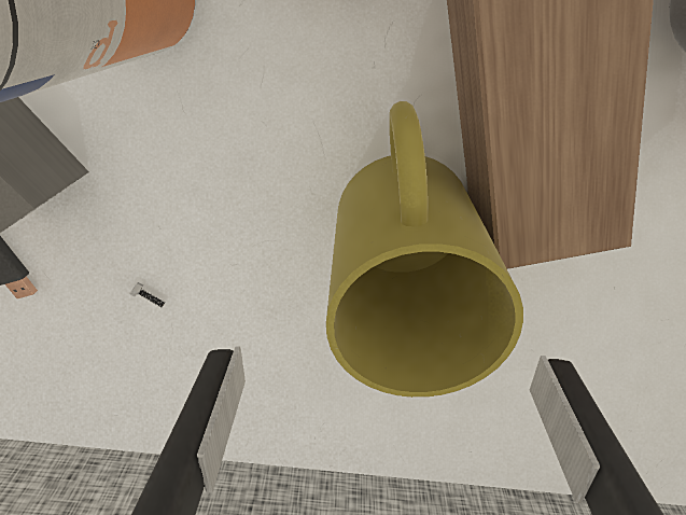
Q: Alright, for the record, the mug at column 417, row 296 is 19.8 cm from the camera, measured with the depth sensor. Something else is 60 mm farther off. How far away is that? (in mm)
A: 258 mm
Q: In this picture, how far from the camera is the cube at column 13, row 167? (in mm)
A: 166 mm
